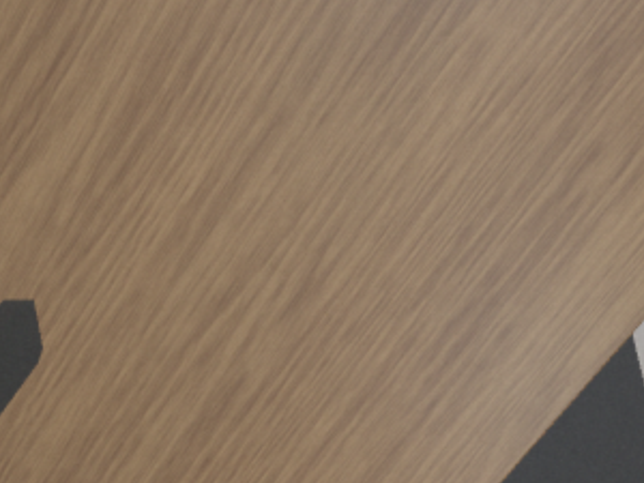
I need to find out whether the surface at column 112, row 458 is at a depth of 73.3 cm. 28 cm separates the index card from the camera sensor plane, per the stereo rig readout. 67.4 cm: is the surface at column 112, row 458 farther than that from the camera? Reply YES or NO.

NO

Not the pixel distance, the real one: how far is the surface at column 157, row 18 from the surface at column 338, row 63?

8.9 cm

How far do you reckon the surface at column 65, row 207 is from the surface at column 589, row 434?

82.2 cm

